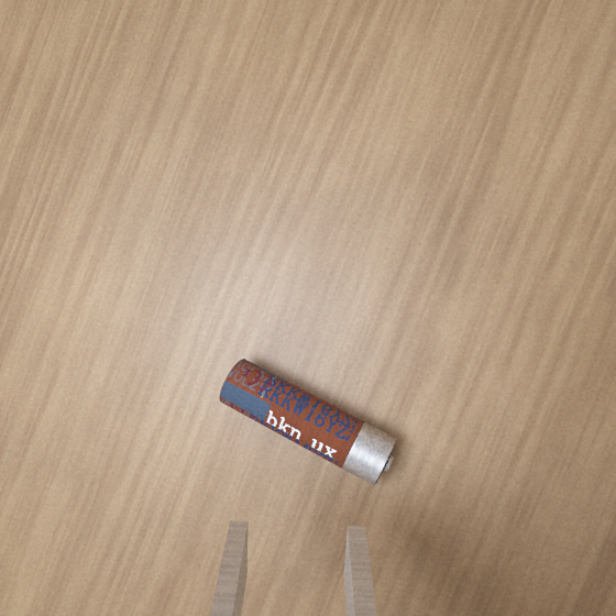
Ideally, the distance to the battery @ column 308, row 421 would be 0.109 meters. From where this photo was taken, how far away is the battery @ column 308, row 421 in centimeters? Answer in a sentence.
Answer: The distance from the camera to the battery @ column 308, row 421 is 15.4 cm.
